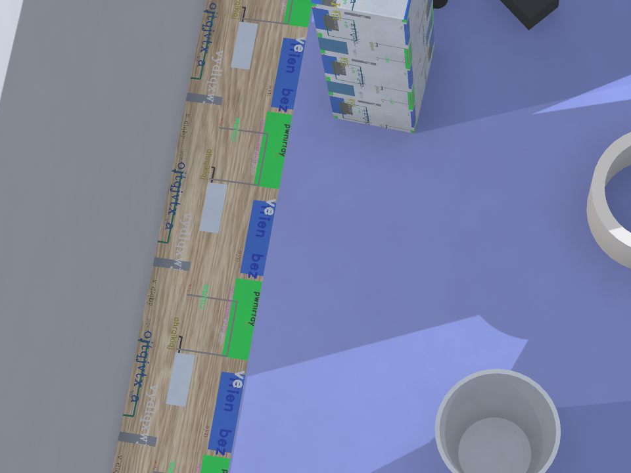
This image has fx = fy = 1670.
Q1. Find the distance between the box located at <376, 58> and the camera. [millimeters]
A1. 1125 mm

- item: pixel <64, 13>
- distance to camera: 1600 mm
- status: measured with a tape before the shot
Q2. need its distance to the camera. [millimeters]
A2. 1600 mm

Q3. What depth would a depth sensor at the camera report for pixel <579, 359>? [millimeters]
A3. 1194 mm

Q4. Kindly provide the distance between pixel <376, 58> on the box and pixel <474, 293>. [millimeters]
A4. 197 mm

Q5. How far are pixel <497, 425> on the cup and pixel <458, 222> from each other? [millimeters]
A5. 154 mm

